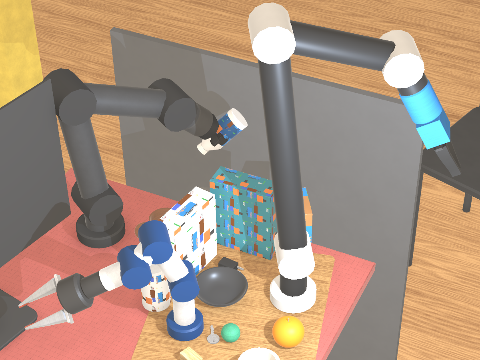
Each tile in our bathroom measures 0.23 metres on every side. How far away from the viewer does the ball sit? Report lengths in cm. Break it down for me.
Real size: about 4.1 cm
Edges: (221, 332), (240, 332)
Size in pixels = 240 - 221 = 19 px
Focal length: about 1040 px
Depth = focal length * real size / size in pixels = 1040 * 4.1 / 19 = 224.4 cm
